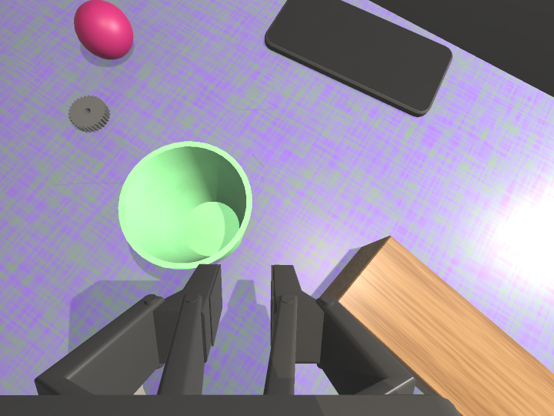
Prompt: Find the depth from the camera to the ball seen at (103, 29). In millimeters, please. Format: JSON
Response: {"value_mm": 235}

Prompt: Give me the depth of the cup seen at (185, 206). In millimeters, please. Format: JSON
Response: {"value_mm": 224}

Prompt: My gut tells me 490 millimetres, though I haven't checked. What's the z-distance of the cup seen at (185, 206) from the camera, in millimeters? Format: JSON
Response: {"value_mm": 224}

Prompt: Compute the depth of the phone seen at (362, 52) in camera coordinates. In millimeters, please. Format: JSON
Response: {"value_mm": 271}

